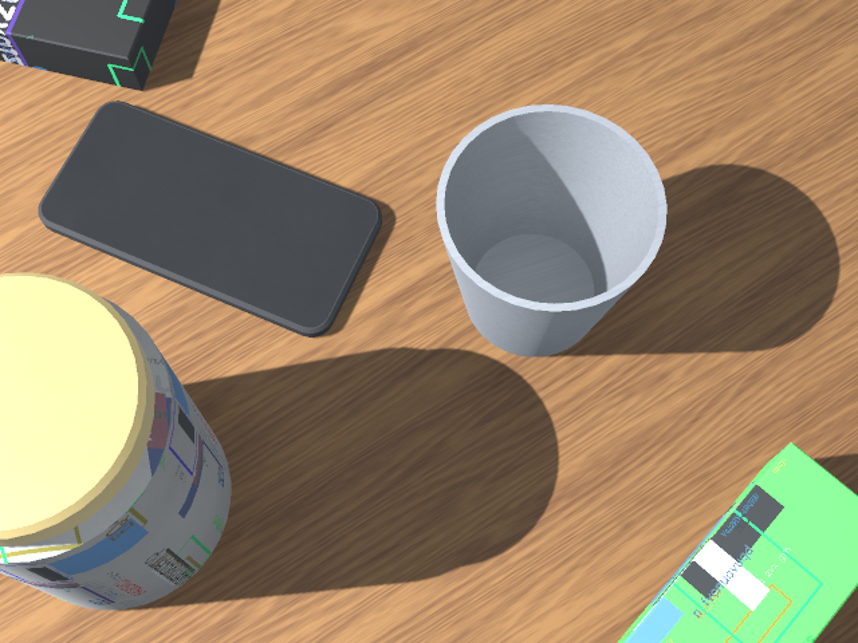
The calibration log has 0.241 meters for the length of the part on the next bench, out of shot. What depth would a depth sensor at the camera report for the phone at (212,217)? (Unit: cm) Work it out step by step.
Real span ≈ 14.4 cm
Opposite edges: (68, 155), (356, 275)
Apparent span = sqrt((356 - 68)^2 + (275 - 155)^2) = 312 px
Focal length ≈ 1150 px
Distance from the camera = focal length * real span / apparent span = 1150 * 14.4 / 312 = 53.1 cm
